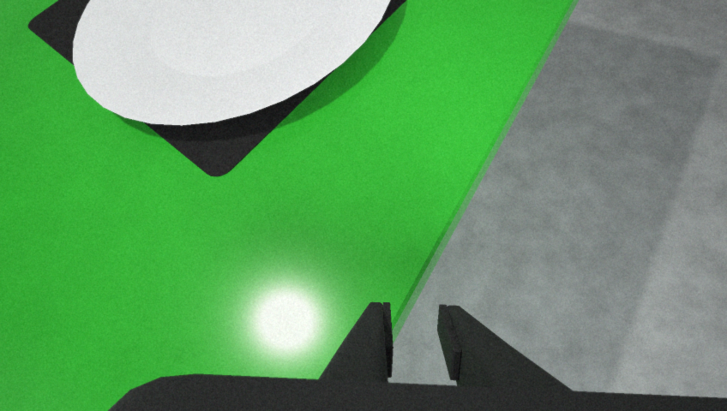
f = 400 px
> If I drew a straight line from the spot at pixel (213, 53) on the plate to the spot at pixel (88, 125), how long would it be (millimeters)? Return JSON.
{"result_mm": 107}
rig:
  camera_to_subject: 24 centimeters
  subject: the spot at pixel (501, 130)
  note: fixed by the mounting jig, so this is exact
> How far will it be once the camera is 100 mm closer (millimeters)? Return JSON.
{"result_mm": 140}
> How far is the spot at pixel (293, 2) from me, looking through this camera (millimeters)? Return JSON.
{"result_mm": 315}
